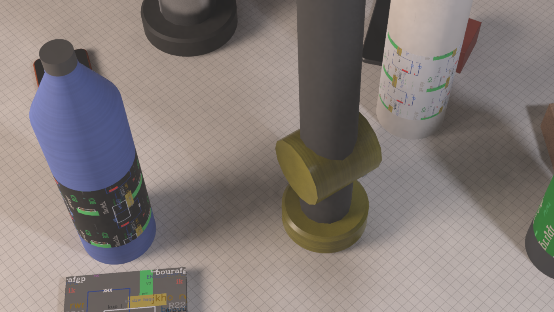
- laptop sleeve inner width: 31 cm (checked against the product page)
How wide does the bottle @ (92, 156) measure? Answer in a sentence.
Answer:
The bottle @ (92, 156) has a width of 8.6 cm.
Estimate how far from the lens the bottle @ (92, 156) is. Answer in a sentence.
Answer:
Measured from the camera, the bottle @ (92, 156) is 76.3 cm away.
